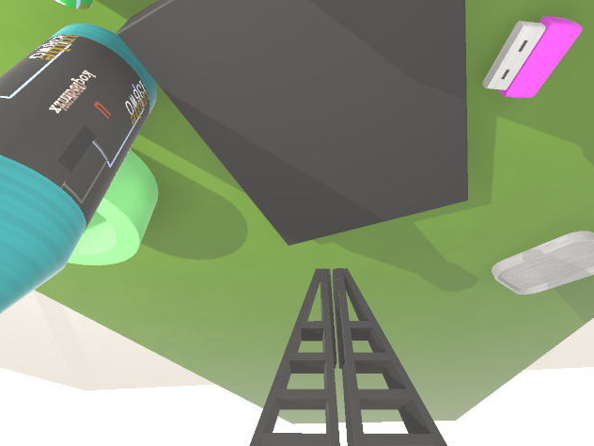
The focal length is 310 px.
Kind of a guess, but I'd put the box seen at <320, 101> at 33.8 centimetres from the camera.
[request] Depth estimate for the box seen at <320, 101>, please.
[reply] 16.8 centimetres
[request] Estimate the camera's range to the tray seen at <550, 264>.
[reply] 33.6 centimetres
